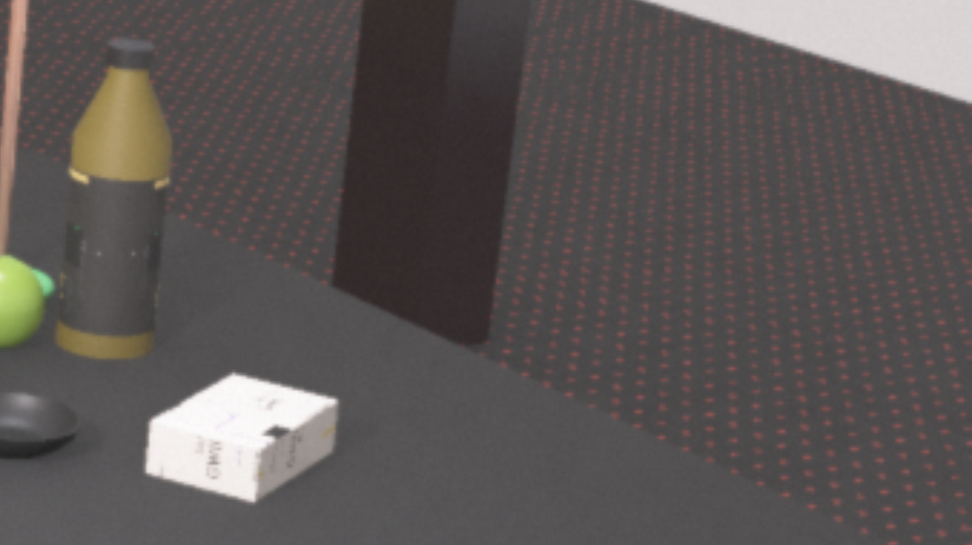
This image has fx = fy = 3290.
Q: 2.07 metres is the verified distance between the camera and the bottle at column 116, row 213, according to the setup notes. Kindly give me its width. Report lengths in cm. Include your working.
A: Depth ≈ 207.0 cm (as stated)
Edges: (70, 195), (165, 203)
Size in the image = √((165 − 70)² + (203 − 195)²) = 95 px
Actual size = depth × size in the image / focal length = 207.0 × 95 / 3290 = 6.0 cm
